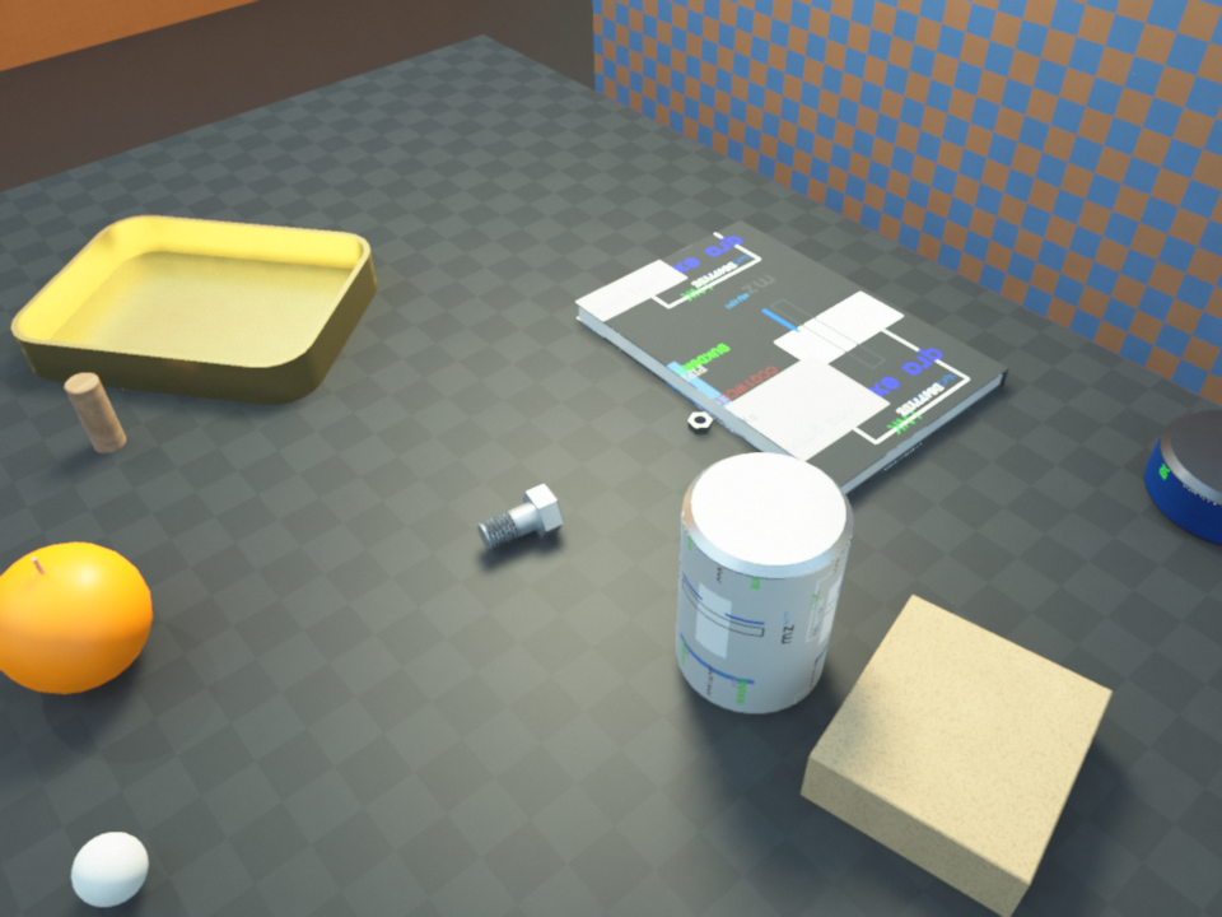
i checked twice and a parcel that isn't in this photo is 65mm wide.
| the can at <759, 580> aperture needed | 70mm |
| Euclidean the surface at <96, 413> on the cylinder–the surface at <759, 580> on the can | 424mm |
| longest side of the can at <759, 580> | 126mm |
